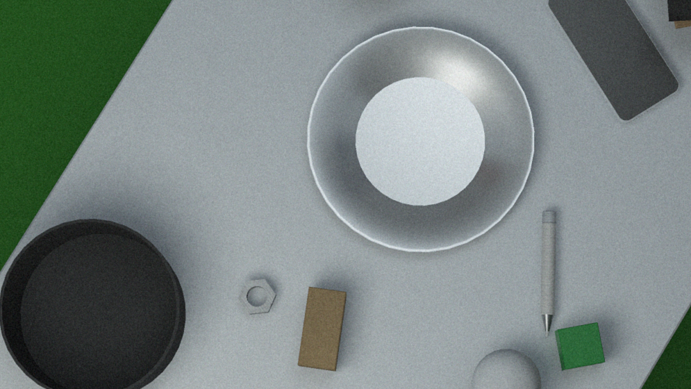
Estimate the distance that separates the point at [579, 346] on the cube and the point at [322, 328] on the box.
That's roughly 0.8 feet.
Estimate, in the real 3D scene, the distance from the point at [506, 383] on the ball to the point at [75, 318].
About 1.4 feet.
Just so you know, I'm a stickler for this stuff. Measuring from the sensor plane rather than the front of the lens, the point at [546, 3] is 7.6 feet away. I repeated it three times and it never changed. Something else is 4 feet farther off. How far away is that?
Going by the figure you gave, it's 11.6 feet.
